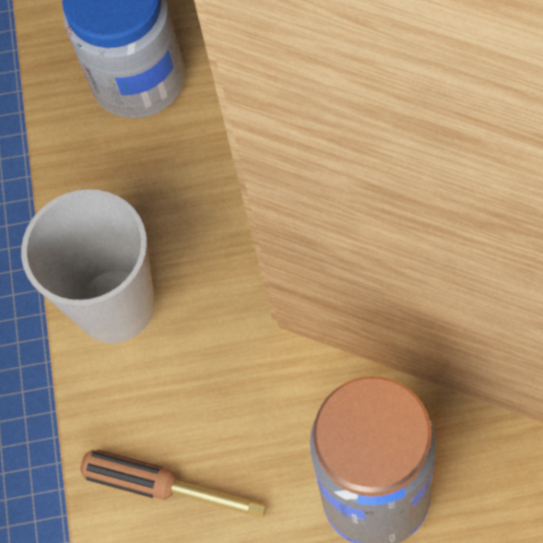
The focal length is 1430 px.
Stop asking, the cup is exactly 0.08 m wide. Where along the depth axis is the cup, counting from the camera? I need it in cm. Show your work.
True size ≈ 8.0 cm (from the question)
Edge pixels: (58, 307), (138, 216)
Apparent size = √((138 - 58)² + (307 - 216)²) = 121 px
Depth = focal length · true size / apparent size = 1430 · 8.0 / 121 = 94.5 cm
